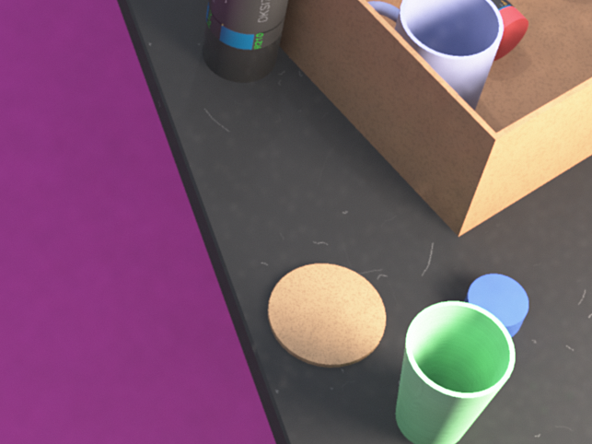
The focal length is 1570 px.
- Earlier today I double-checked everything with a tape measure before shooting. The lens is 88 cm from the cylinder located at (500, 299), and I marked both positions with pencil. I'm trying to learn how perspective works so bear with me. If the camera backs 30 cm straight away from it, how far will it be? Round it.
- It works out to 118 cm.
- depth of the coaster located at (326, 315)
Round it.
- The distance from the camera to the coaster located at (326, 315) is 87 cm.
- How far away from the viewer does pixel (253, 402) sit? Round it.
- The distance from the camera to pixel (253, 402) is 140 cm.
